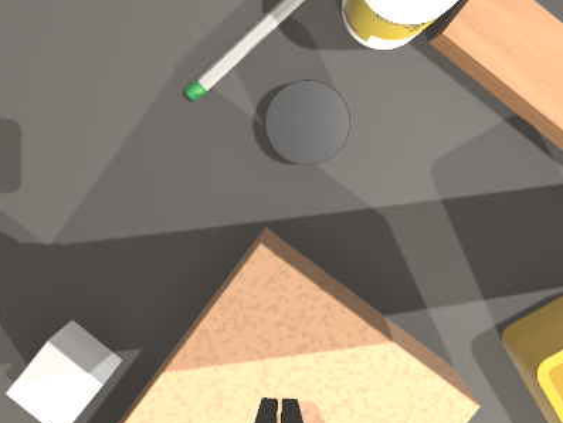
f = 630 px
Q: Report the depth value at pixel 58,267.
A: 0.441 meters
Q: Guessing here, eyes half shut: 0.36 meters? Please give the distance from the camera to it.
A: 0.441 meters
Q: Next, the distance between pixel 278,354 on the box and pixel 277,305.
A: 0.029 meters
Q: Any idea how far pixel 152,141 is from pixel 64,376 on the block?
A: 0.163 meters
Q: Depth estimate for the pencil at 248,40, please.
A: 0.409 meters
